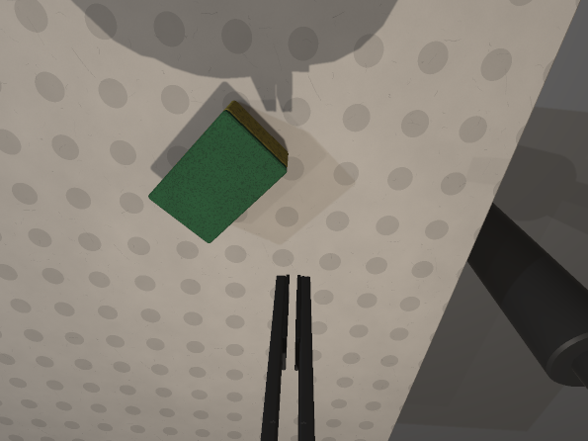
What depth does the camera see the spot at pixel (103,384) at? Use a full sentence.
The depth at the spot at pixel (103,384) is 40.5 cm.
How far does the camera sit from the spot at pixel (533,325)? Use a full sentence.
Seen from the camera, the spot at pixel (533,325) lies at a depth of 37.3 cm.
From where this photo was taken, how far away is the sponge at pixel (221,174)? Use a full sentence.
The distance from the camera to the sponge at pixel (221,174) is 22.9 cm.
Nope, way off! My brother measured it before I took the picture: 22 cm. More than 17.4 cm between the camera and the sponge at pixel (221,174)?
Yes
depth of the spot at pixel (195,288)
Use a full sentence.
The distance between the lens and the spot at pixel (195,288) is 31.5 cm.
